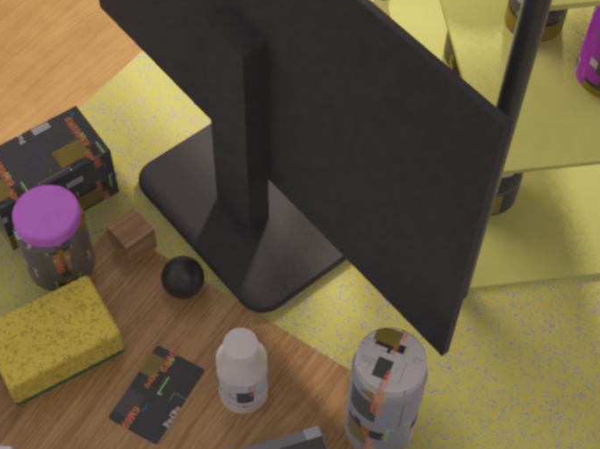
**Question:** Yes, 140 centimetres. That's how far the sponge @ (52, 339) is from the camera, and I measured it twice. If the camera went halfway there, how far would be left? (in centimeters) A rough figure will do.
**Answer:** It works out to 70 centimetres.

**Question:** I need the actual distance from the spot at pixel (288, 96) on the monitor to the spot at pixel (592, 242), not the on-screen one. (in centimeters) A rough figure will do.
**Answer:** It comes to 52 centimetres.

